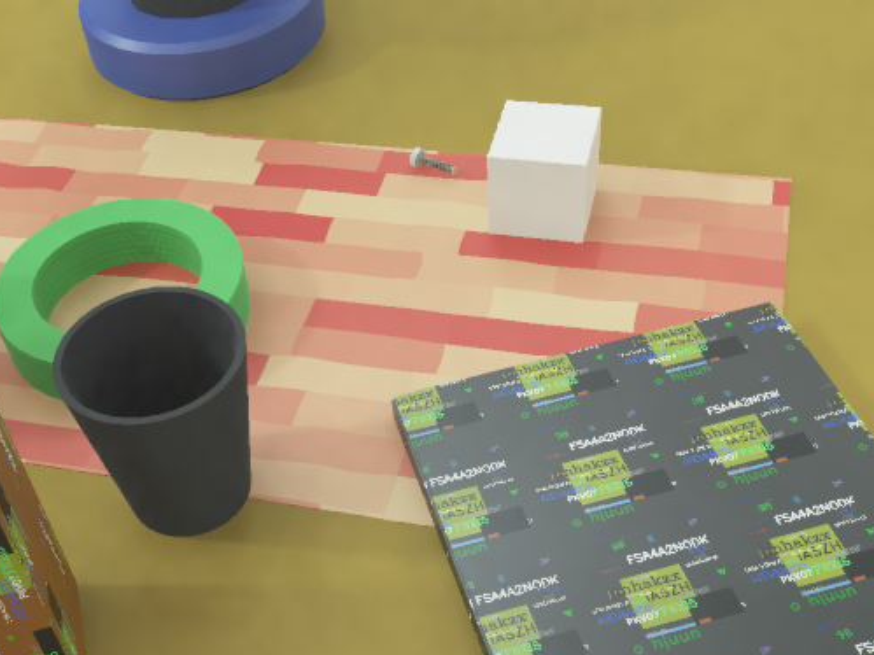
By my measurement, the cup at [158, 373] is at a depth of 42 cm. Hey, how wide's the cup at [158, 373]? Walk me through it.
Distance ≈ 42.0 cm (as stated)
Opposite edges: (97, 455), (245, 361)
Size in pixels = √((245 - 97)² + (455 - 361)²) = 175 px
Focal length ≈ 1230 px
Physical size = distance · size in pixels / focal length = 42.0 · 175 / 1230 = 6.0 cm
